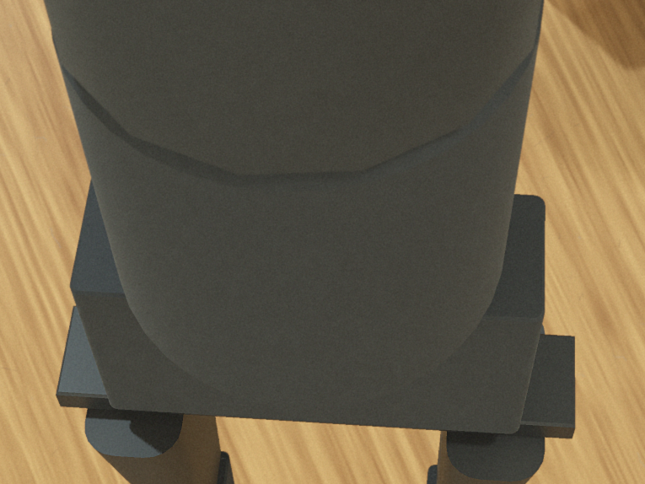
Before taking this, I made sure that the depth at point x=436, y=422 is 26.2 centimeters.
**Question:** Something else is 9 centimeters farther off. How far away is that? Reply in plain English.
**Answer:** That would be 35.2 centimeters.

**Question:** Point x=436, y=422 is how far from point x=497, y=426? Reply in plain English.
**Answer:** I get 1.1 centimeters.

